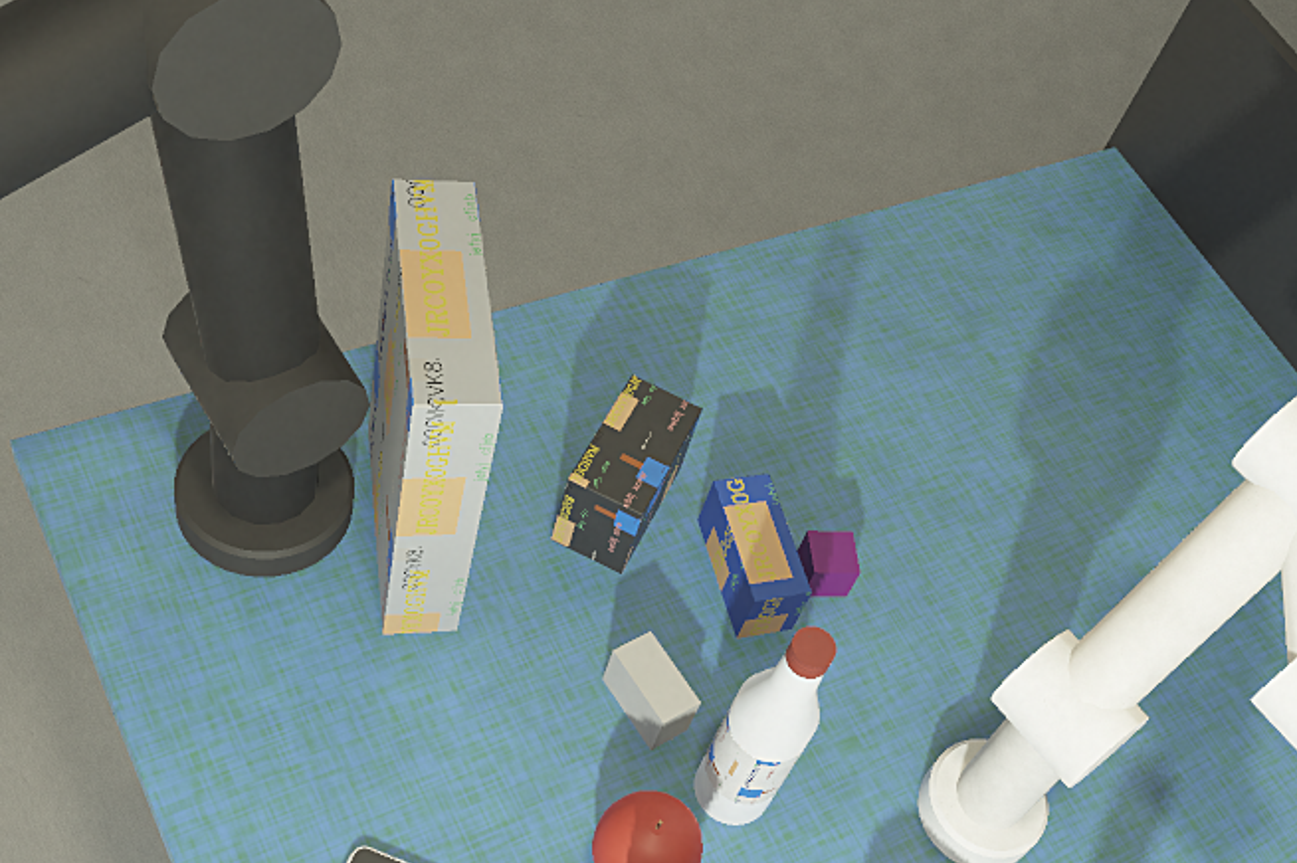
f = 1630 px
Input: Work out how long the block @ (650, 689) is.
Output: 3 inches.
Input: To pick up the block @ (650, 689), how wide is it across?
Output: 2 inches.
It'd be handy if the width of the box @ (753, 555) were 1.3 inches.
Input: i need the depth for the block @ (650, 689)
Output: 47.9 inches.
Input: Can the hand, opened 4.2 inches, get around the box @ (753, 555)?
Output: Yes.
